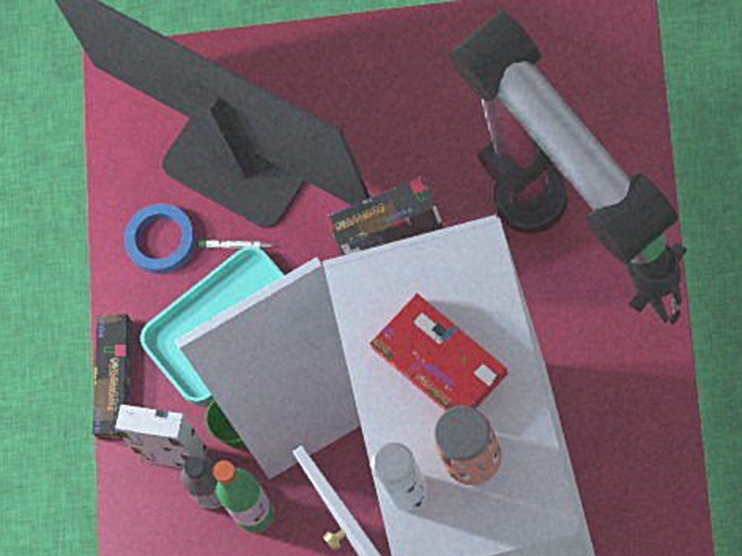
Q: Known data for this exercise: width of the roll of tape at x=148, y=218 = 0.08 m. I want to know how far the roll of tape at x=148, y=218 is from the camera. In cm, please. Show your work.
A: Real size = 8.0 cm (your figure)
Endpoints: (135, 263), (184, 214)
Size in the image = √((184 - 135)² + (263 - 214)²) = 69 px
Focal length ≈ 2820 px
Distance = focal length · real size / size in the image = 2820 · 8.0 / 69 = 327.0 cm
